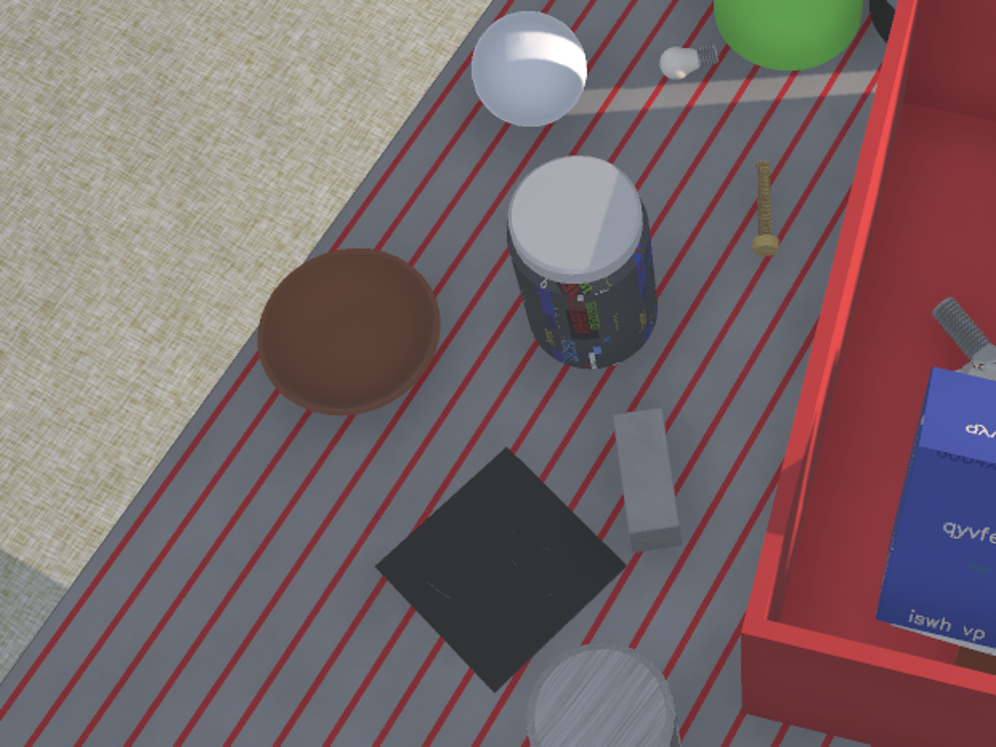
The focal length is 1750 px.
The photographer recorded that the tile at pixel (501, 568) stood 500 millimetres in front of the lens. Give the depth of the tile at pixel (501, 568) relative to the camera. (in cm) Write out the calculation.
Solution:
Distance from the camera ≈ 50.0 cm (as stated)
Answer: 50.0 cm
